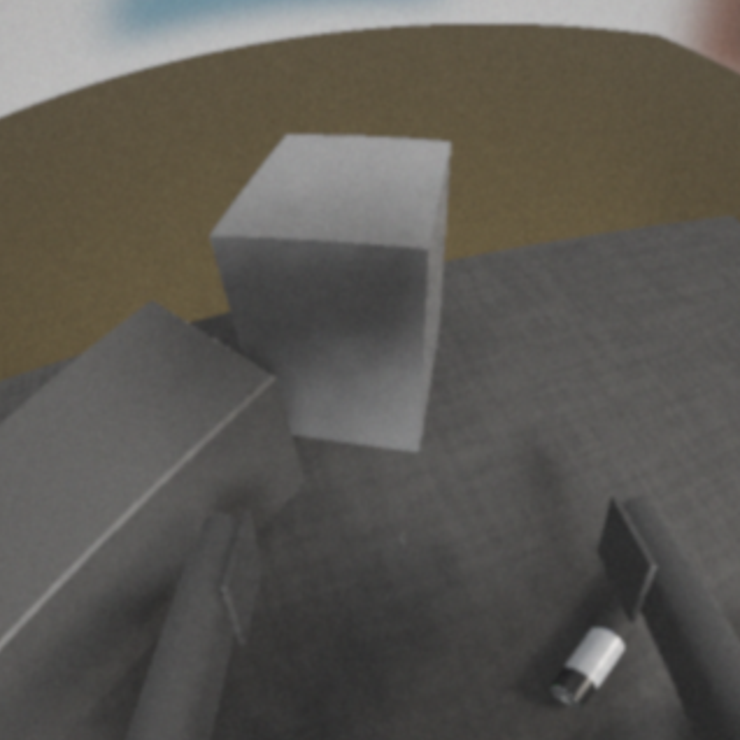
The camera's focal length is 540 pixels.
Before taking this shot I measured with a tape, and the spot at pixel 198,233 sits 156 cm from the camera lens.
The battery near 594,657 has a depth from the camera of 10 cm.
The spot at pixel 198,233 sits 156 cm from the camera.
